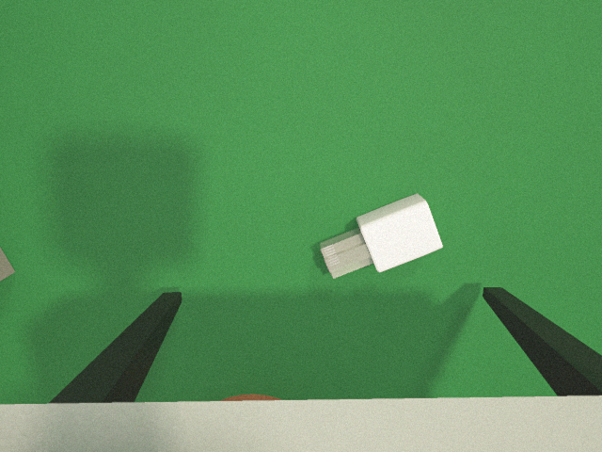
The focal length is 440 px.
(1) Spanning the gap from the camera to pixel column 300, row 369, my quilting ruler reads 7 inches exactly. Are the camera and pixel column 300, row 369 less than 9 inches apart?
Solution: Yes.
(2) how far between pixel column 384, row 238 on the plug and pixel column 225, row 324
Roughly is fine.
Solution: 3 inches.
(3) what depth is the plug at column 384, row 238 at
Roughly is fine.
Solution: 6 inches.
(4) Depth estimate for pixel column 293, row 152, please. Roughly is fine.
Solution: 6 inches.
